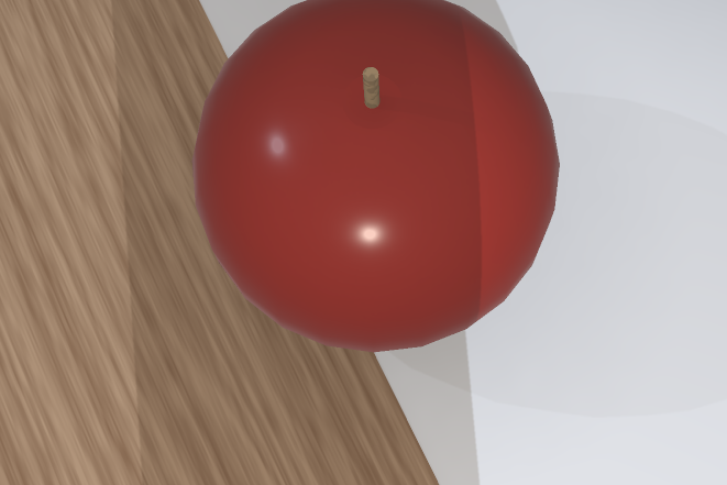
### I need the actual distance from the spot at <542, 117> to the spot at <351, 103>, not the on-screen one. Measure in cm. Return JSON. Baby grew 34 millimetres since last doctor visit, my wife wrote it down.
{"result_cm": 3.7}

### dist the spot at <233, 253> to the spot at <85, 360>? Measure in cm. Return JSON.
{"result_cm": 5.8}

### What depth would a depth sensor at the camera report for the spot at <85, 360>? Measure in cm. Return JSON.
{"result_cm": 25.3}

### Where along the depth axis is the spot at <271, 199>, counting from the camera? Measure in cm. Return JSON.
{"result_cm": 20.2}

